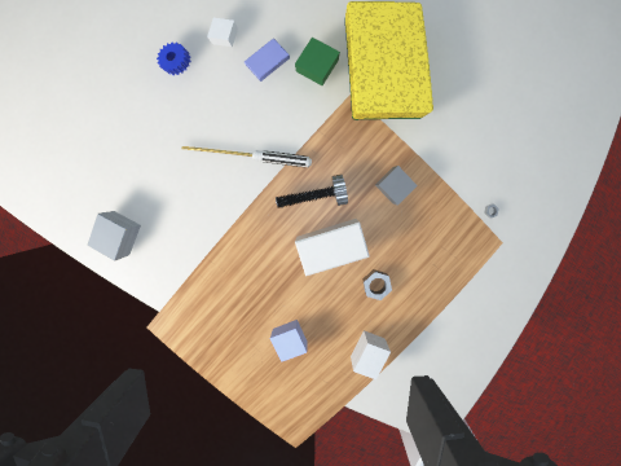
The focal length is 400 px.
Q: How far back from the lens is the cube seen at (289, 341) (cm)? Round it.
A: It's roughly 38cm from the lens.
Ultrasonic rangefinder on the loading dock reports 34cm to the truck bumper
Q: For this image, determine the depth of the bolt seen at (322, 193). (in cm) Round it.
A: Somewhere near 37cm.
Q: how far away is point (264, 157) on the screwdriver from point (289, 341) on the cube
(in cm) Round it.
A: I get 18cm.
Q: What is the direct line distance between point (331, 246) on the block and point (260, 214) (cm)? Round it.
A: They're about 8cm apart.
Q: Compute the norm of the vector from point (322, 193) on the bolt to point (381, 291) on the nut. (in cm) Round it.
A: Somewhere around 11cm.
